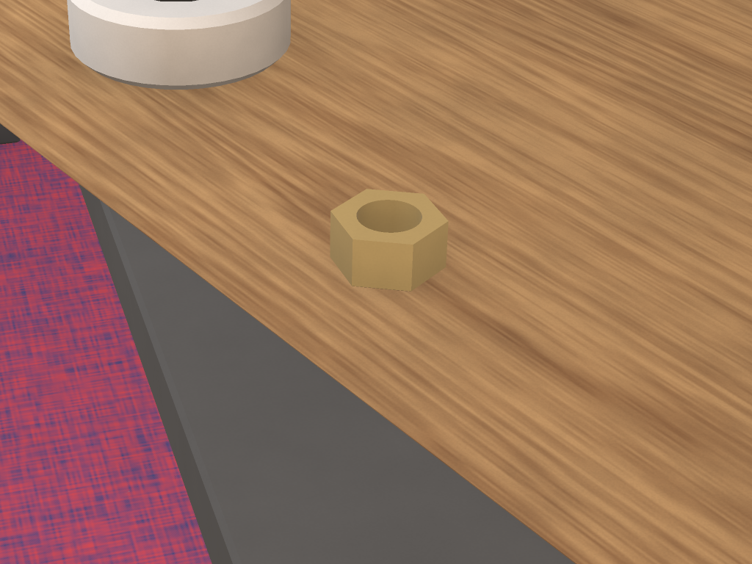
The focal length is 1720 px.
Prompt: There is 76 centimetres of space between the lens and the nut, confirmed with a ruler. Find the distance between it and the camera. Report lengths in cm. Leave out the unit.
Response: 76

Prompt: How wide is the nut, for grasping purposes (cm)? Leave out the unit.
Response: 5.3

